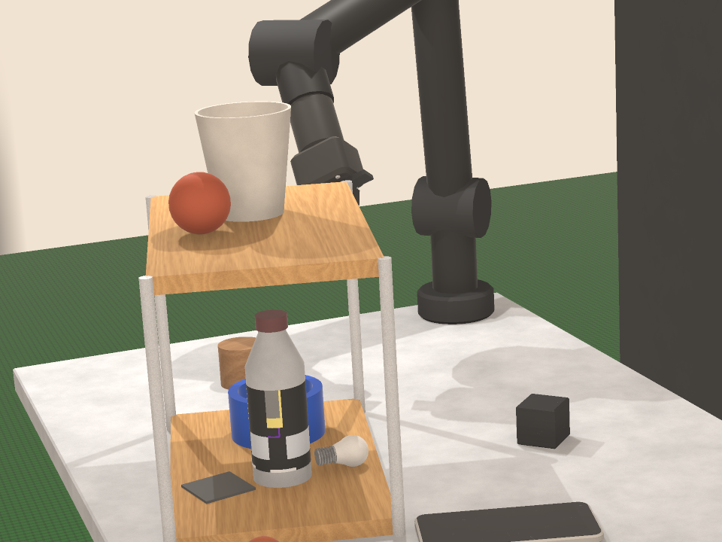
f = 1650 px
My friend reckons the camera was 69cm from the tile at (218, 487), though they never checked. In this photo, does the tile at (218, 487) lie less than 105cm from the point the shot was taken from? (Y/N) N
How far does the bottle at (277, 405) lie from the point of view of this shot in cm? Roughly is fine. It's about 152cm away.
